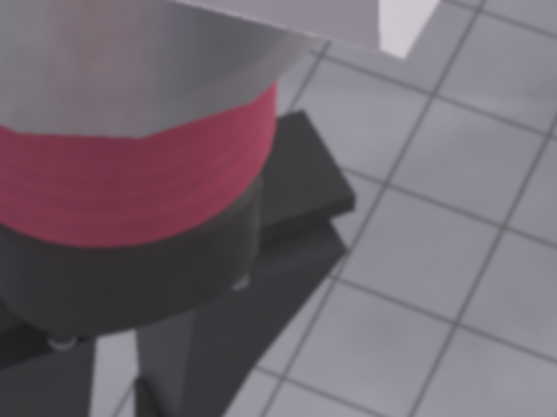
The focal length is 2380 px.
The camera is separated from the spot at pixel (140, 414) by 502 mm.
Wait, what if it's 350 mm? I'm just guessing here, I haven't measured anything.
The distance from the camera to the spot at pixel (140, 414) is 502 mm.
